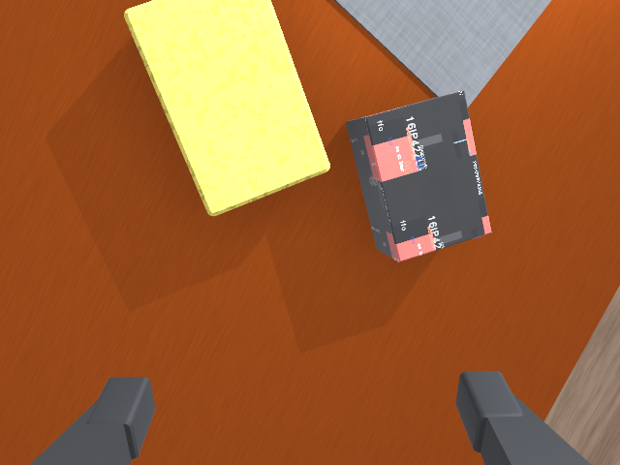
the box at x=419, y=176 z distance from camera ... 27.7 centimeters
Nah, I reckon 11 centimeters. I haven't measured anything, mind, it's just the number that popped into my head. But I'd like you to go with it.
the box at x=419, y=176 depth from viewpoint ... 27.7 centimeters
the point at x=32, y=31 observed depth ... 26.8 centimeters
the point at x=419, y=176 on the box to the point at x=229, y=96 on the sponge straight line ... 11.3 centimeters
